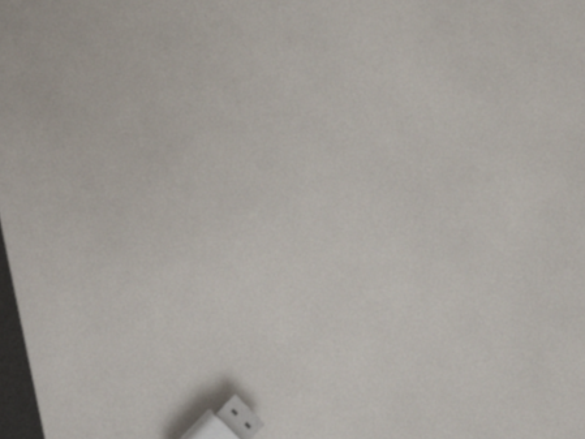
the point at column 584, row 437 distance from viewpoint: 8.5 in
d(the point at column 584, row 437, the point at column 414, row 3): 7.6 in
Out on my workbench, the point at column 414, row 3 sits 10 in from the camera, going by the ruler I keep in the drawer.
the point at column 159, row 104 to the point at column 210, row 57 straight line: 1.1 in
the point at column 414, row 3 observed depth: 10 in
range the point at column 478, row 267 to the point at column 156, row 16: 6.3 in
